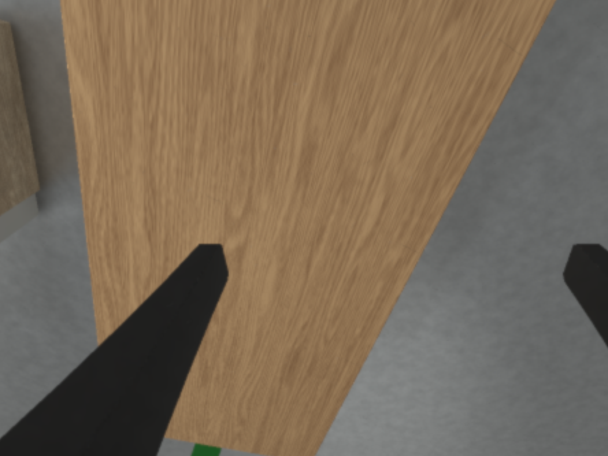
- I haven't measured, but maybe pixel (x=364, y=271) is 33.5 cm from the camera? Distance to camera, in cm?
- approx. 63.8 cm
